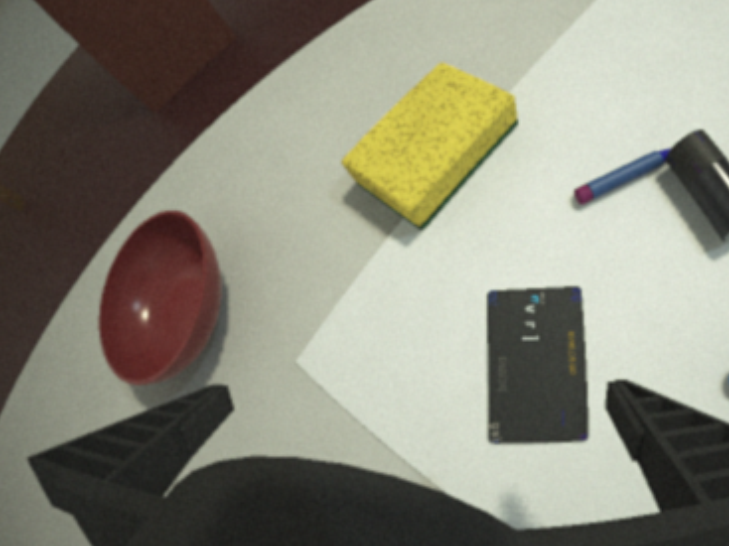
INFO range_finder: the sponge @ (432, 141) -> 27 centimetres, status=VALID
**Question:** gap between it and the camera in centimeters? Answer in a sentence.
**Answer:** The camera depth at the sponge @ (432, 141) is 27 centimetres.

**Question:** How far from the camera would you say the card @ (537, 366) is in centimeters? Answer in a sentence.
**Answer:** The card @ (537, 366) sits 23 centimetres from the camera.

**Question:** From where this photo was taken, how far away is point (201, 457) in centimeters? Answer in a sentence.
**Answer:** The range from the camera to point (201, 457) is 31 centimetres.

